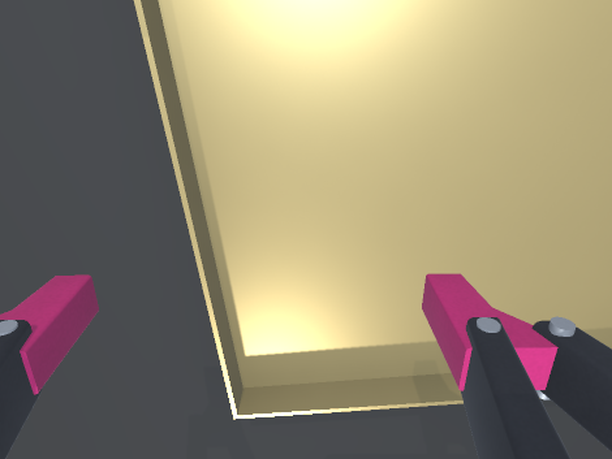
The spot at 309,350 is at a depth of 8 inches.
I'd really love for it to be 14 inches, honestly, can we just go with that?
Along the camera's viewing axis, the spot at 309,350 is 8 inches out.
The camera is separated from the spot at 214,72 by 6.1 inches.
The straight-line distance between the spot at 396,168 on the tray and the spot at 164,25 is 3.9 inches.
